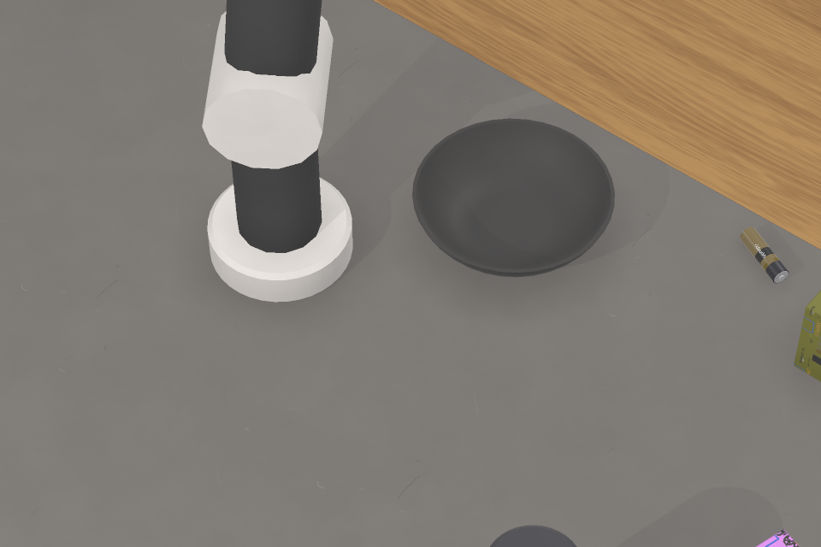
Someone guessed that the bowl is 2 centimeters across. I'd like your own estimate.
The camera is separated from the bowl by 189 centimeters.
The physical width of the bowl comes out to 16 centimeters.
